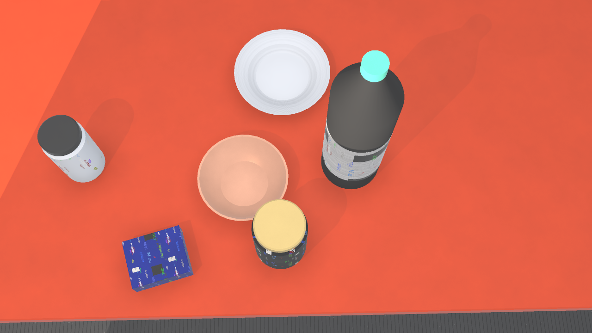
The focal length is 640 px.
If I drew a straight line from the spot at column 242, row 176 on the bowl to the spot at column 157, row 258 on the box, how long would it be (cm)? 17.4 cm or so.
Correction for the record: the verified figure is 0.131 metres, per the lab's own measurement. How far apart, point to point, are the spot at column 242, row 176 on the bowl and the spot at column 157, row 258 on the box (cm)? Using the given value, 13.1 cm.
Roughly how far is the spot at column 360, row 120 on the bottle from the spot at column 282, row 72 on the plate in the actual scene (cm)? I get 23.8 cm.
